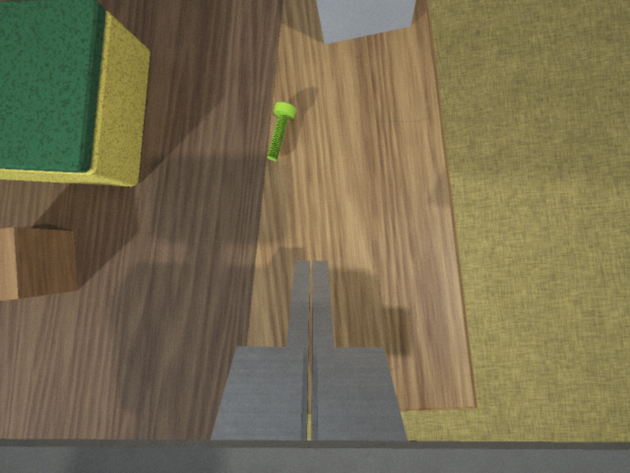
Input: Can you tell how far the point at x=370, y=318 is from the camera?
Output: 15.2 centimetres.
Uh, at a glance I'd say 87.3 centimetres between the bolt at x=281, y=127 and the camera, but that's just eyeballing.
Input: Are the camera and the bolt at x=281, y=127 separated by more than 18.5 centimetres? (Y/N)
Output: N.
